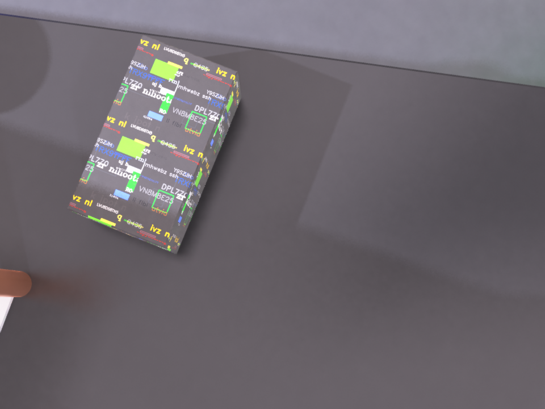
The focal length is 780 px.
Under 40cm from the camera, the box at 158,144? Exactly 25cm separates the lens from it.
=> yes
